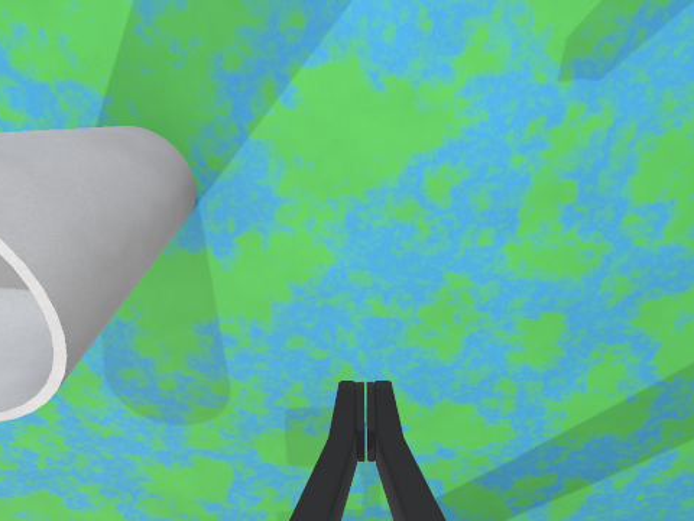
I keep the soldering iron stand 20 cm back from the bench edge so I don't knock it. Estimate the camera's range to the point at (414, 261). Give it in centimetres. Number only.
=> 19.5
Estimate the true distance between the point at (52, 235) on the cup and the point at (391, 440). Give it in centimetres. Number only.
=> 9.8
